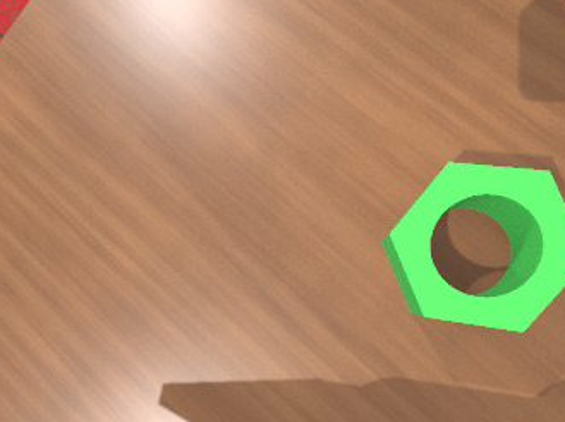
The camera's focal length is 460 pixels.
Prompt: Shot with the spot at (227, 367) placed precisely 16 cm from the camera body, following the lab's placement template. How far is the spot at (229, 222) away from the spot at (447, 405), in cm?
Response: 9.6 cm.

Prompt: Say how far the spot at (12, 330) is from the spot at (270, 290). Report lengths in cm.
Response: 10.6 cm.

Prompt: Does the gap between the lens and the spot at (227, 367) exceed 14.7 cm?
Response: Yes.

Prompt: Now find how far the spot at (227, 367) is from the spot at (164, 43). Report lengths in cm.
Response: 12.4 cm.

